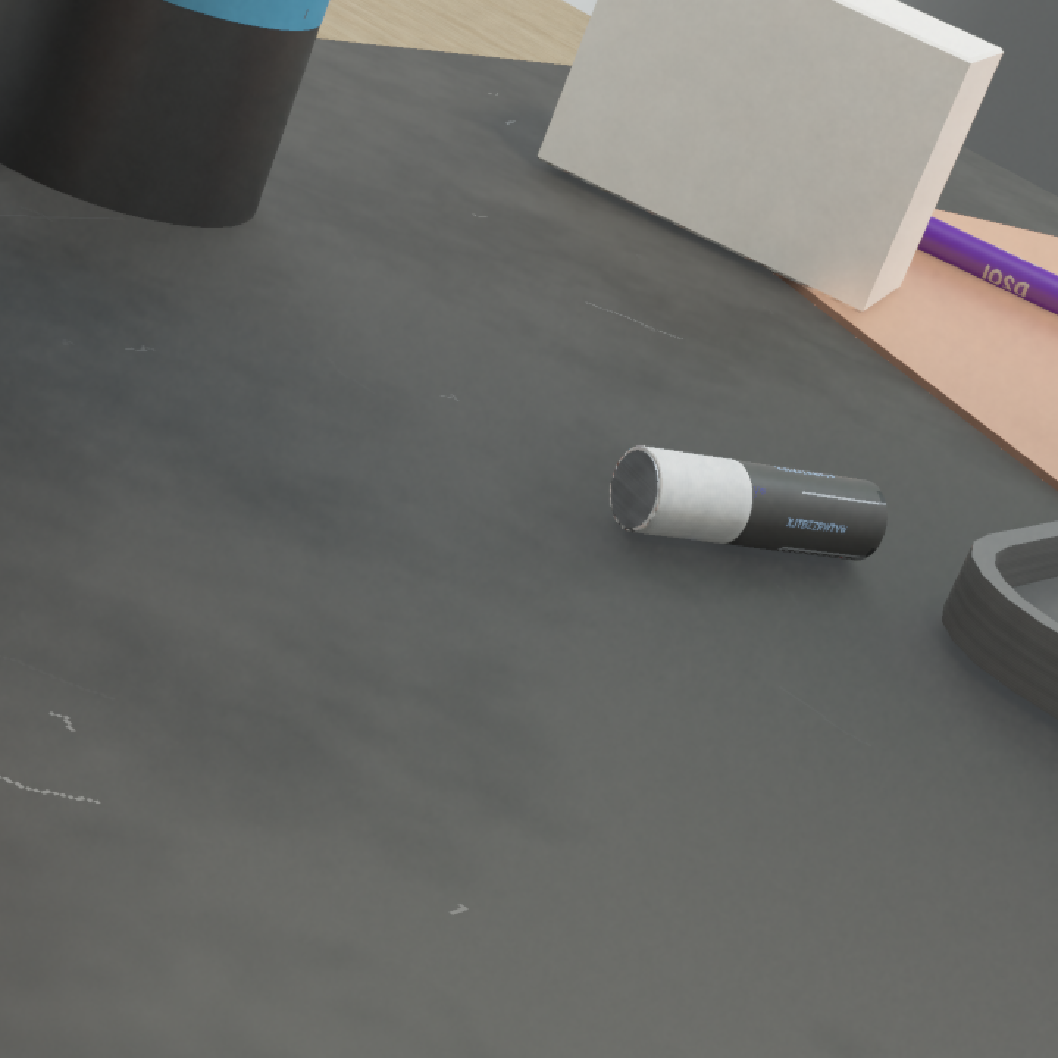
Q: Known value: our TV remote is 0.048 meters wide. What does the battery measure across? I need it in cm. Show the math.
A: Depth ~ 43.4 cm
Edge pixels: (742, 546), (754, 463)
Apparent size = sqrt((754 - 742)**2 + (546 - 463)**2) = 84 px
Focal length ~ 2600 px
Real size = depth * apparent size / focal length = 43.4 * 84 / 2600 = 1.4 cm
